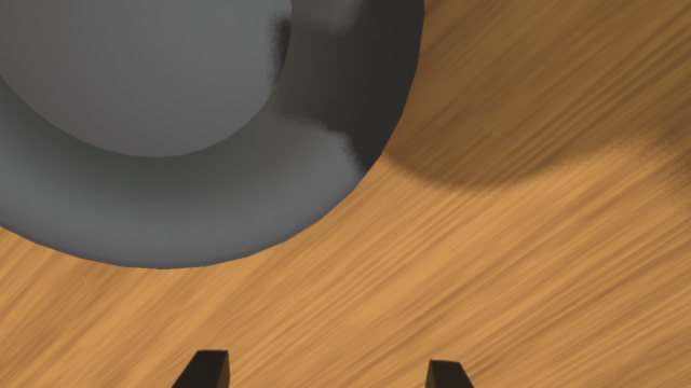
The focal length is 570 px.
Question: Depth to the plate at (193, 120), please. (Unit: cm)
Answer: 16.6

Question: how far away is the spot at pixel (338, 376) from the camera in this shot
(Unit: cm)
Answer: 22

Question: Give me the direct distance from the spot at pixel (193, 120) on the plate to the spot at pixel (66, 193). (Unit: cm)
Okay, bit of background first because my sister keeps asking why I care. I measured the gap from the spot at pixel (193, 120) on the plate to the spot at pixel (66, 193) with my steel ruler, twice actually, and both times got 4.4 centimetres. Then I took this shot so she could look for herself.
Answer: 4.4

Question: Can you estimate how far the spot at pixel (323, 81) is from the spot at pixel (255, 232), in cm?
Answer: 5

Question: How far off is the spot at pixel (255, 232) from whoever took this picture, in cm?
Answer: 16.9

